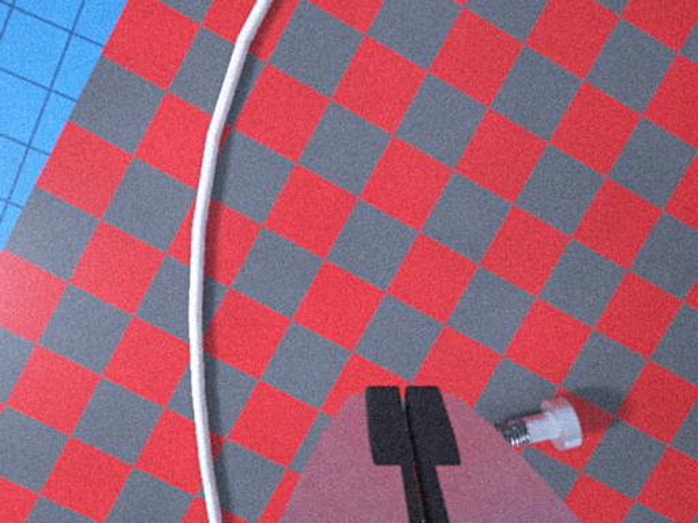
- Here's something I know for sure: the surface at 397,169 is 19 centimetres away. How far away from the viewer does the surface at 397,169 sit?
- 19 centimetres
